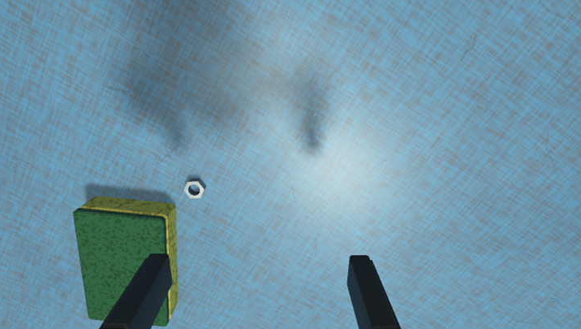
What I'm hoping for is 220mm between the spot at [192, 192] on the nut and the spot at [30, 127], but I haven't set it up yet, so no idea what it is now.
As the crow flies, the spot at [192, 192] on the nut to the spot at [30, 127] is 120mm.
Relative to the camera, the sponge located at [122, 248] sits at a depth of 219mm.
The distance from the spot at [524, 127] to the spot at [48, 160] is 331mm.
